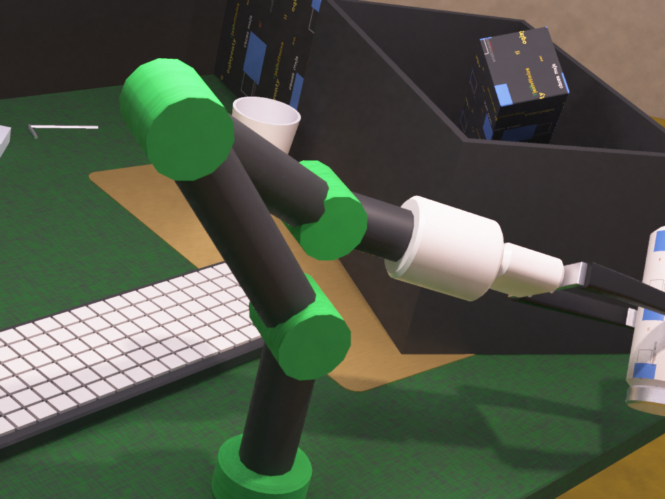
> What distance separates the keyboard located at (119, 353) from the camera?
102.5 centimeters
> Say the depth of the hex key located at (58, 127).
143.6 centimeters
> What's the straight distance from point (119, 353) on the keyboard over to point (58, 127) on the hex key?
49.2 centimeters
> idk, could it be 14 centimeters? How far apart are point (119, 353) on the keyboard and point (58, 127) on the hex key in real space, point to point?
49.2 centimeters
